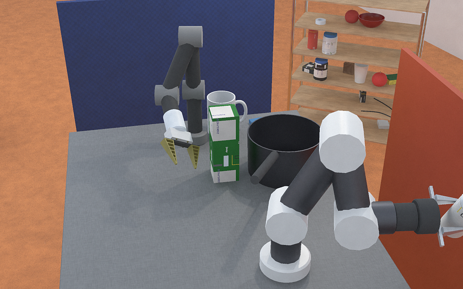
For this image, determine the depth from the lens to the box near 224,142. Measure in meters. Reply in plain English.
The depth of the box near 224,142 is 1.5 m.
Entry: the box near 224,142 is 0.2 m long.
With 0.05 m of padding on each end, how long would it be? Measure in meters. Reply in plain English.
It works out to 0.3 m.
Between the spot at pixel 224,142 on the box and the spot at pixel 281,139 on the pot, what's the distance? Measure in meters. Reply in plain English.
The 3D distance between the spot at pixel 224,142 on the box and the spot at pixel 281,139 on the pot comes to 0.23 m.
